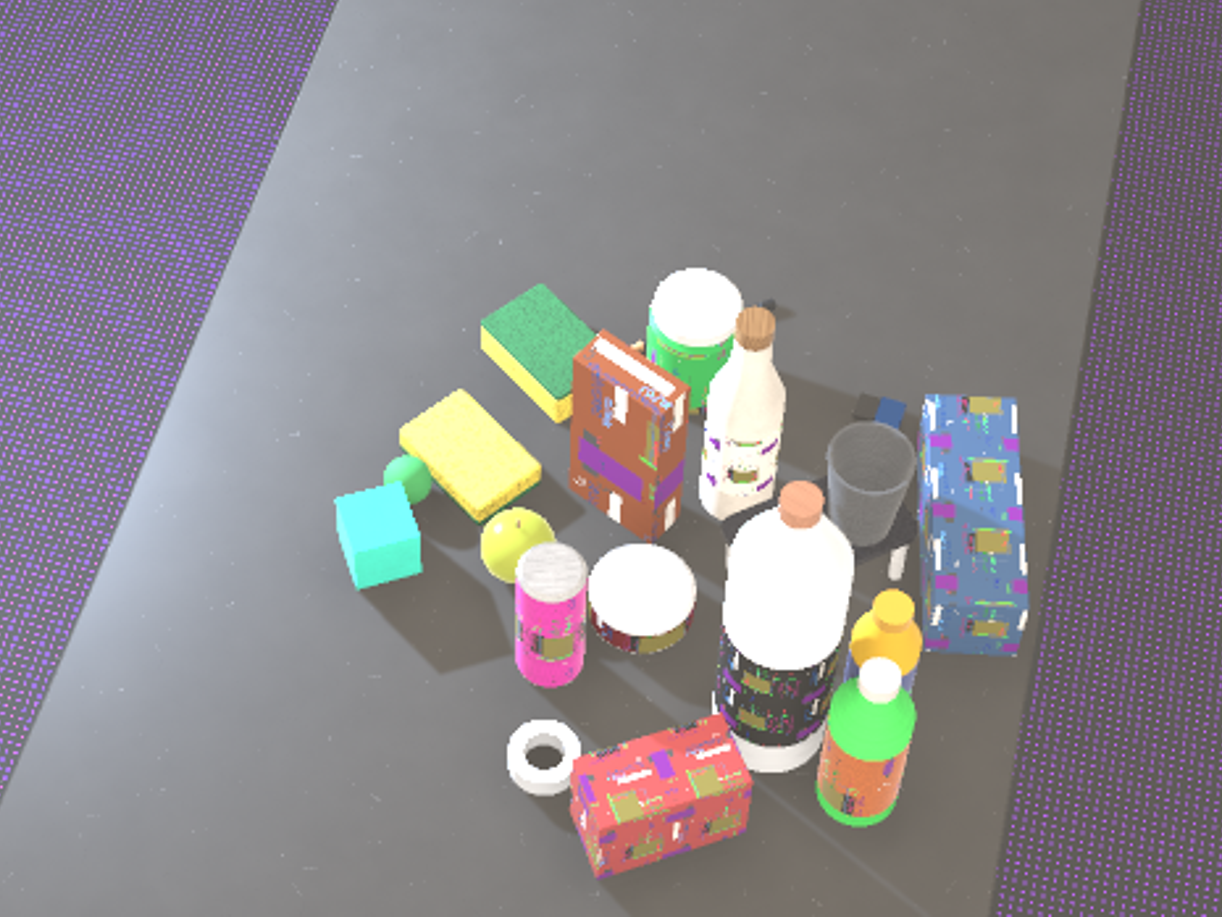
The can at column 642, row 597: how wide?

8 cm

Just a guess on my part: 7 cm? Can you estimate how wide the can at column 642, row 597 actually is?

8 cm

